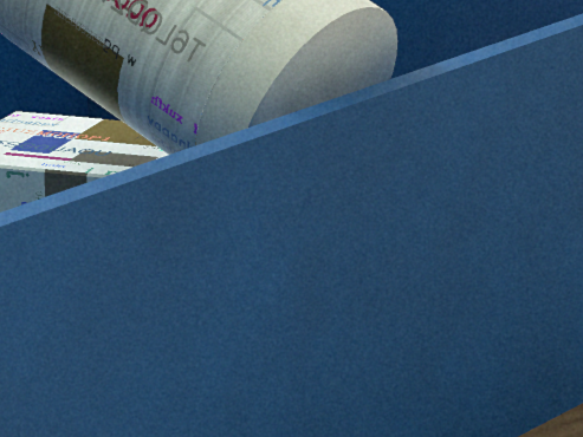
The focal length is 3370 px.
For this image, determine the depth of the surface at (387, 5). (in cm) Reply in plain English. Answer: Approximately 113.7 centimeters.
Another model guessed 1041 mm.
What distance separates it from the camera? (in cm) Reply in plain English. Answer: Roughly 113.7 centimeters from the viewpoint.
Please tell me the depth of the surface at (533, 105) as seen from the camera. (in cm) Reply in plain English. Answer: About 98.4 centimeters.
